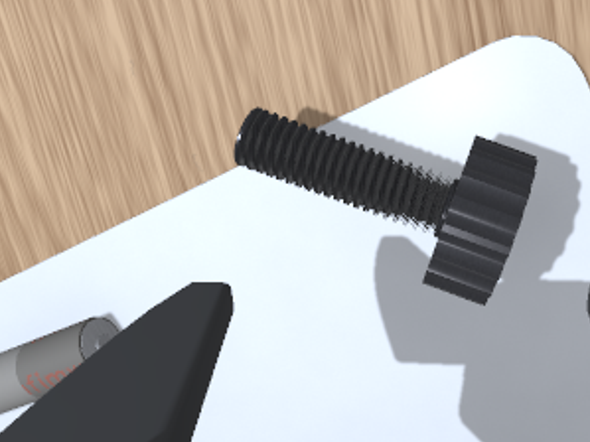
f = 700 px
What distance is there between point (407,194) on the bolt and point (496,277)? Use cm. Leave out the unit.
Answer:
3
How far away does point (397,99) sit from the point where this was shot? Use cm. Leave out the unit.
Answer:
18
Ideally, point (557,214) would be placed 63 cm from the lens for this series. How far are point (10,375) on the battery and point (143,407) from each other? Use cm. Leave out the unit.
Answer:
14
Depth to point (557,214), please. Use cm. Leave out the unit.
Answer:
18
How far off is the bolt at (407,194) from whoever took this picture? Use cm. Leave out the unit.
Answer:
16
